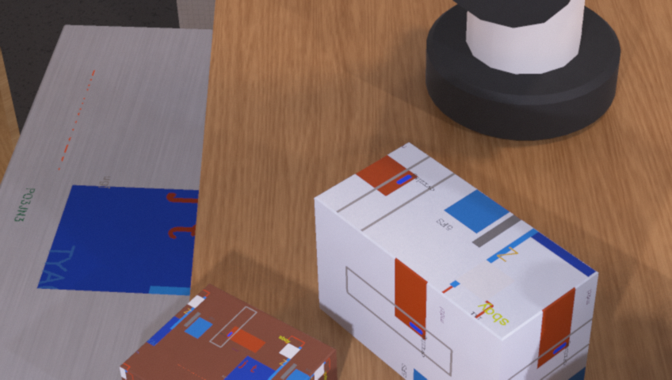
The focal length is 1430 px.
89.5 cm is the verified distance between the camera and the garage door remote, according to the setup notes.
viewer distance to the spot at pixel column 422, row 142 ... 87.5 cm
